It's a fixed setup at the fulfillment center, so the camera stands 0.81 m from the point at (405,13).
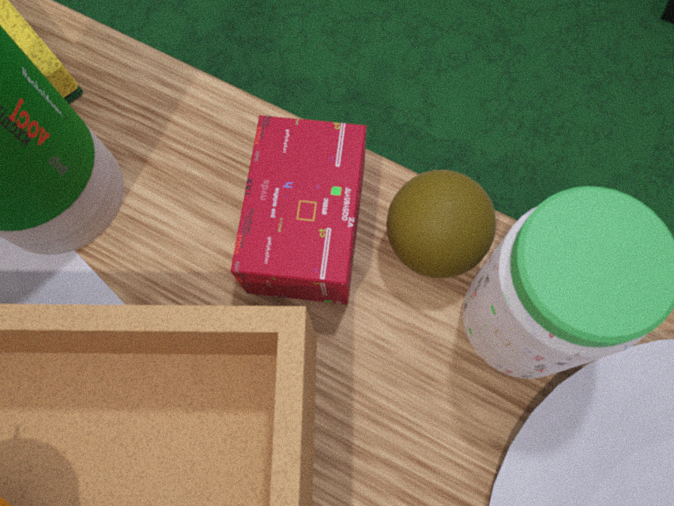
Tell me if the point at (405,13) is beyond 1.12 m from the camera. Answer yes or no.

no

